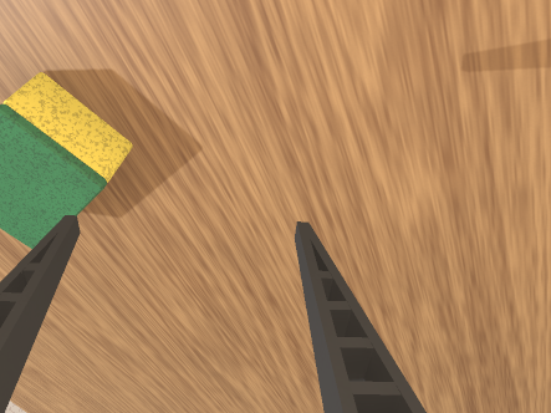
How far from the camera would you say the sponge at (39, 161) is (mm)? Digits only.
191
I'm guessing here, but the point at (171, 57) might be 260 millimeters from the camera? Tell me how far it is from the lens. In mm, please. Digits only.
184
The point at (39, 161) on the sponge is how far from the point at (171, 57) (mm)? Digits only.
80
